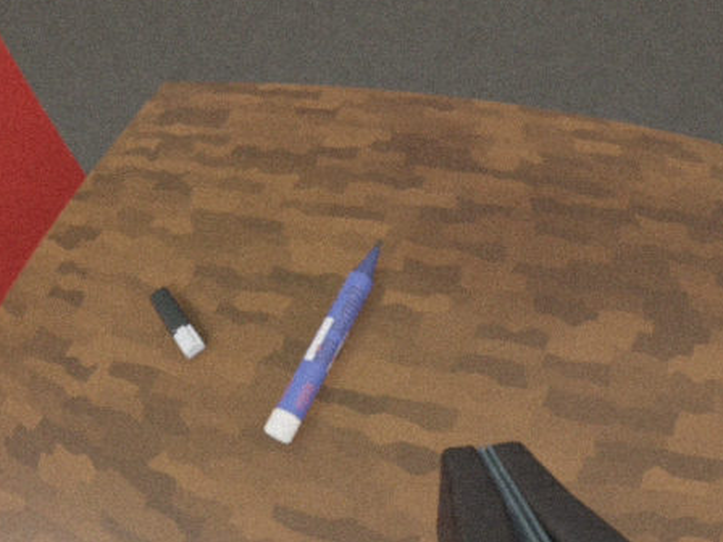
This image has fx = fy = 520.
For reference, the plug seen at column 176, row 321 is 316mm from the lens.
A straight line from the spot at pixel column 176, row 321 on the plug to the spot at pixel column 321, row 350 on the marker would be 100mm long.
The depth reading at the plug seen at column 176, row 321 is 316mm.
